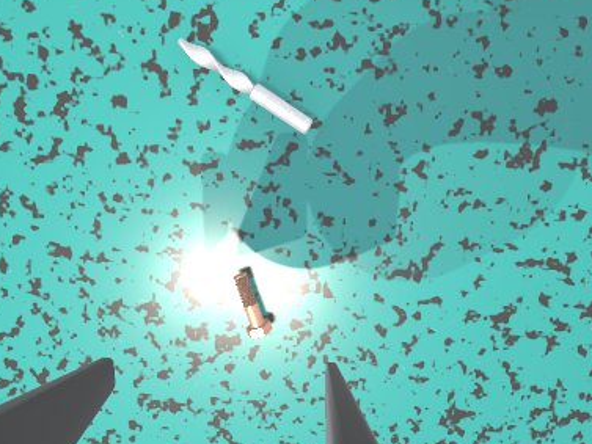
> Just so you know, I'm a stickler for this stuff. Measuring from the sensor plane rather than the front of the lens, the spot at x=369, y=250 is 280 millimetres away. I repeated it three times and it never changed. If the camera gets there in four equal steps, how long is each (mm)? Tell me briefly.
It works out to 70 millimetres.
